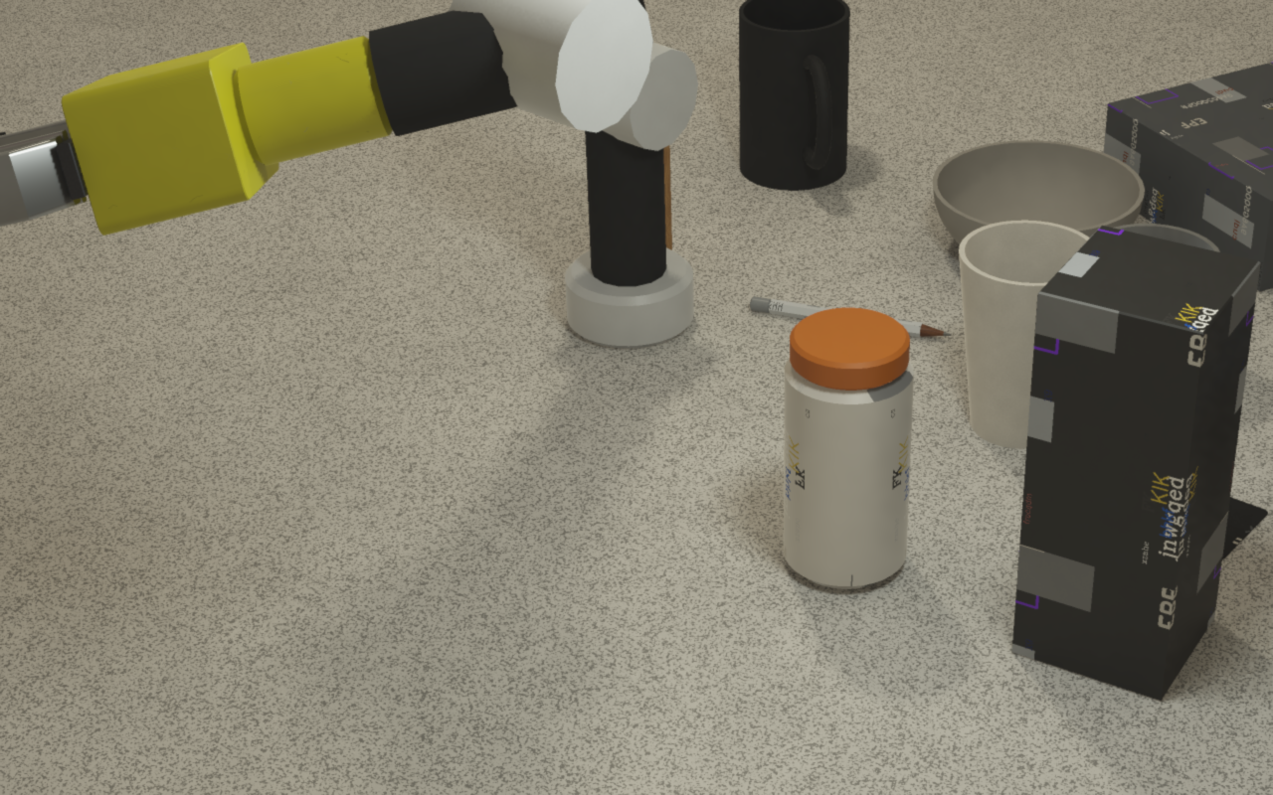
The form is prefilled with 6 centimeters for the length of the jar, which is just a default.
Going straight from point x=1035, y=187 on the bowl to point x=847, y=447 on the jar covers 44 centimeters.
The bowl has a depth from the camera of 147 centimeters.
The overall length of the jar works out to 14 centimeters.
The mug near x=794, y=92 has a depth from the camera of 149 centimeters.
